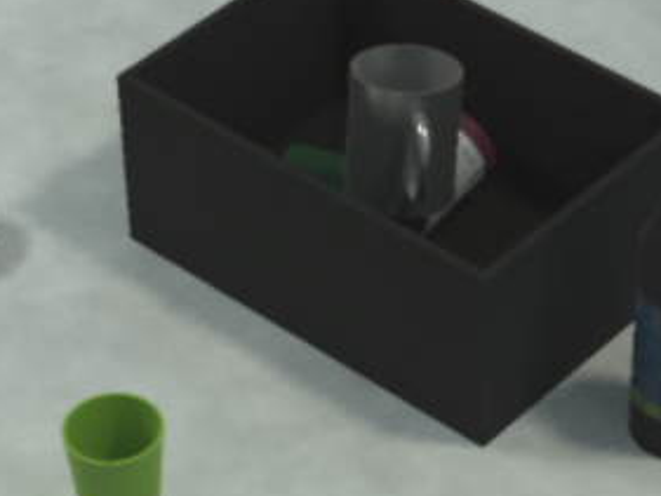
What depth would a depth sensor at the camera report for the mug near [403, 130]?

2.34 metres

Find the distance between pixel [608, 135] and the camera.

2.44 metres

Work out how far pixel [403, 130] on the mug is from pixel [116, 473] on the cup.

0.37 metres

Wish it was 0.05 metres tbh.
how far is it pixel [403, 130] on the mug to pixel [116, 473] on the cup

0.37 metres

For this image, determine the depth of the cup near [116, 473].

2.17 metres

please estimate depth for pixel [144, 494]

2.2 metres

